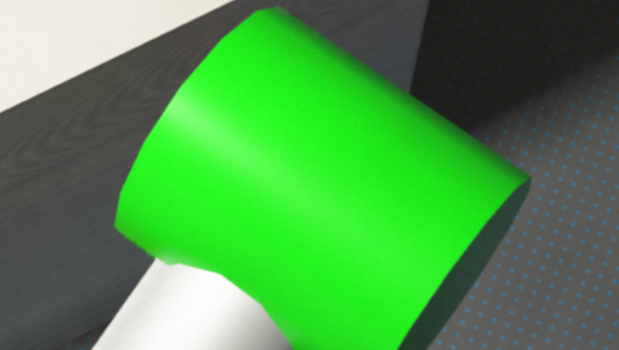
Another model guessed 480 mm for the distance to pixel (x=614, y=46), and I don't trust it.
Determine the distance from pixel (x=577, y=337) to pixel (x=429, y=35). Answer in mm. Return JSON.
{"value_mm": 237}
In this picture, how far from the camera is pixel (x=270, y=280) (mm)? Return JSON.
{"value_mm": 470}
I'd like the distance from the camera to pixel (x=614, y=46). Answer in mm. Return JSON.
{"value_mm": 1325}
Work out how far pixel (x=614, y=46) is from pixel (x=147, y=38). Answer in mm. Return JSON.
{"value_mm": 516}
